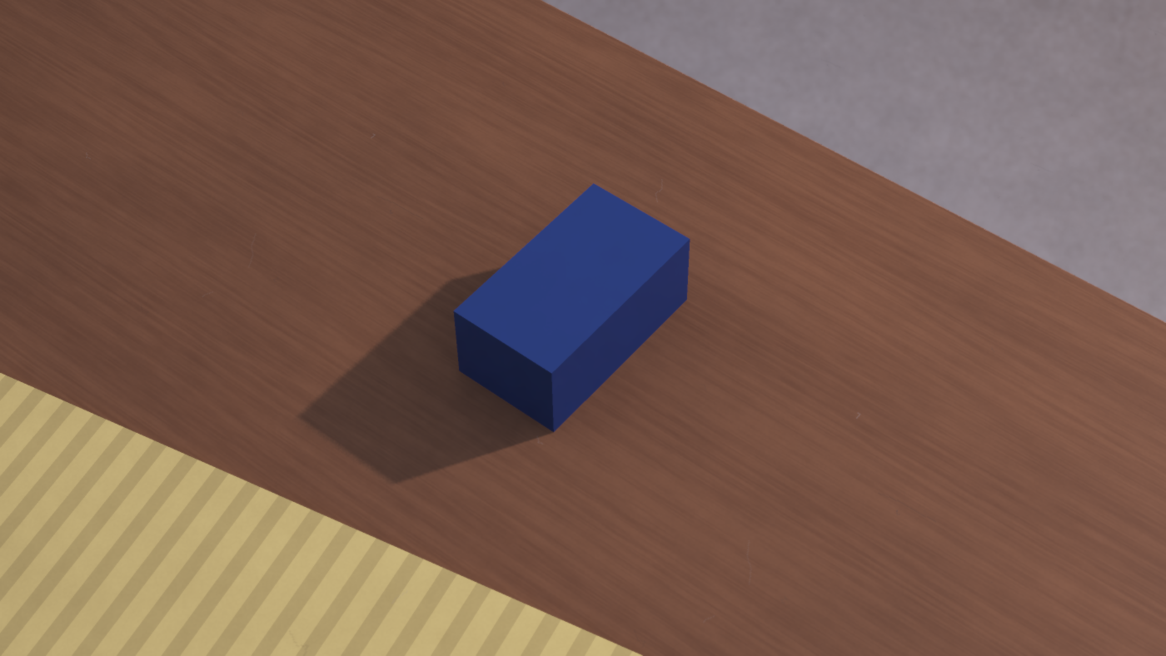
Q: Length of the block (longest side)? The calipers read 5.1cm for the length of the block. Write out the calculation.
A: Physical size = 5.1 cm (as stated)
There's nothing to calculate: the length is 5.1 cm.
